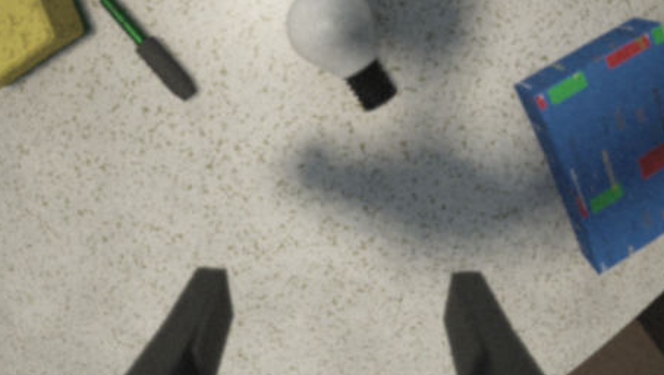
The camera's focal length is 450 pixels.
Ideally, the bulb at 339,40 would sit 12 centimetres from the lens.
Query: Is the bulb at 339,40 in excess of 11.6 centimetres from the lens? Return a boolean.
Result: True
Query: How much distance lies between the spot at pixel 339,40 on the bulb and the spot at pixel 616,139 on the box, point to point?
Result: 13.3 centimetres
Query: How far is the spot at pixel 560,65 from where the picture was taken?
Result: 18.3 centimetres
